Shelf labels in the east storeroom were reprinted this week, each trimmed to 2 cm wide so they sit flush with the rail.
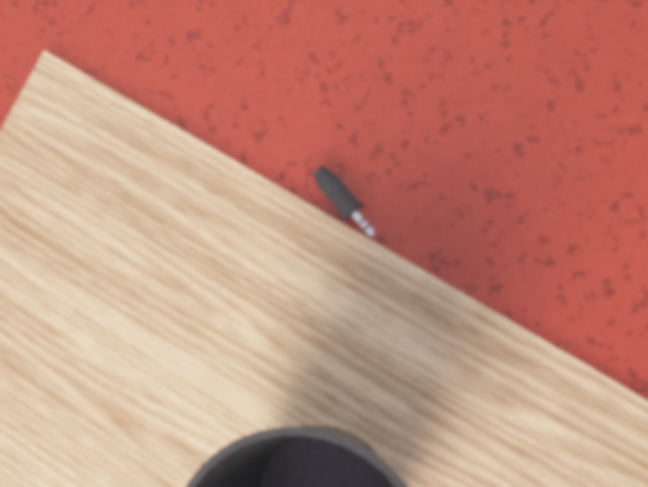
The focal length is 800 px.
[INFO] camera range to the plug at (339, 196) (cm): 37
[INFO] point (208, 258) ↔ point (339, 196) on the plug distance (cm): 7
